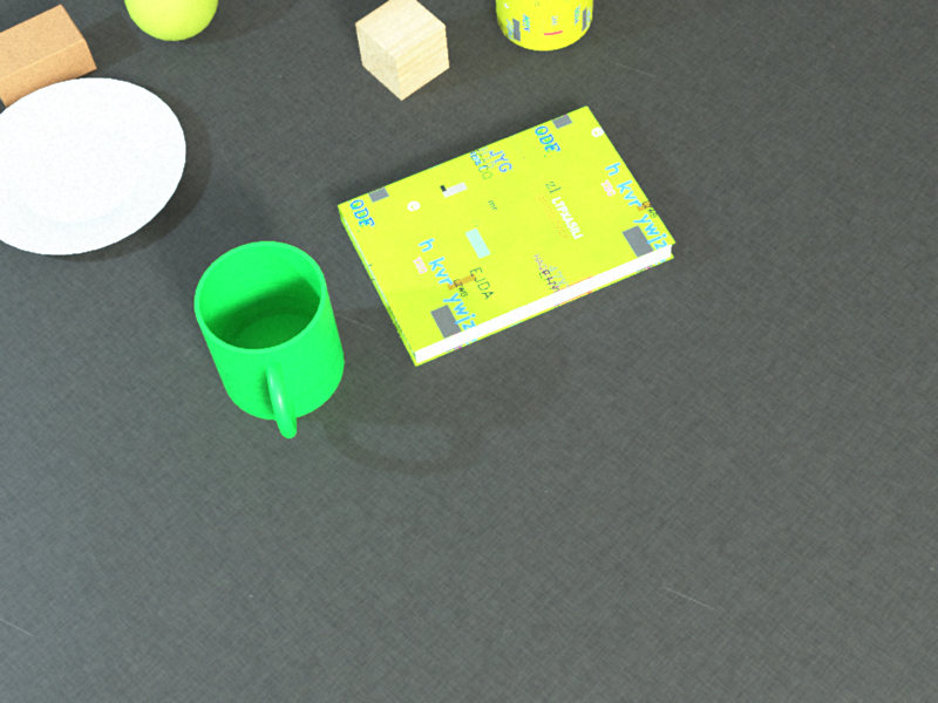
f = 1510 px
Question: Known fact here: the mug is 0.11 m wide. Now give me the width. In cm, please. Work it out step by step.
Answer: Real size = 11.0 cm (as stated)
There's nothing to calculate: the width is 11.0 cm.
